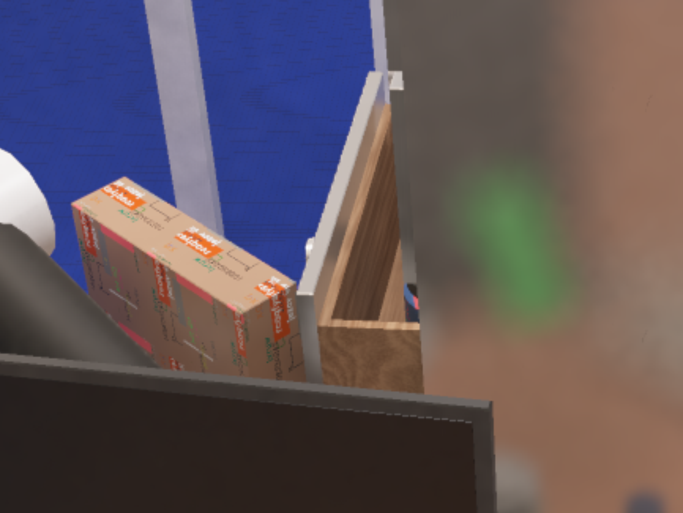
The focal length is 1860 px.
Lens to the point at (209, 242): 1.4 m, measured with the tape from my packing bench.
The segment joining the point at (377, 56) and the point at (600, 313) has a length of 1.7 m.
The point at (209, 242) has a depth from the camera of 1.4 m.
